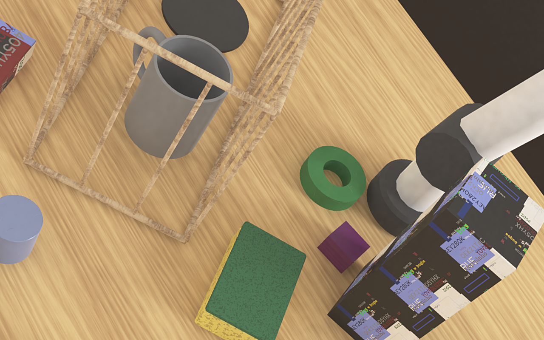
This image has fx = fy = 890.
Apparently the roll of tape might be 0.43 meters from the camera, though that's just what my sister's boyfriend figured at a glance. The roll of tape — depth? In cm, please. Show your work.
Real size ≈ 6.6 cm
Edges: (308, 156), (356, 199)
Apparent size = √((356 − 308)² + (199 − 156)²) = 64 px
Distance from the camera = focal length × real size / apparent size = 890 × 6.6 / 64 = 91.8 cm
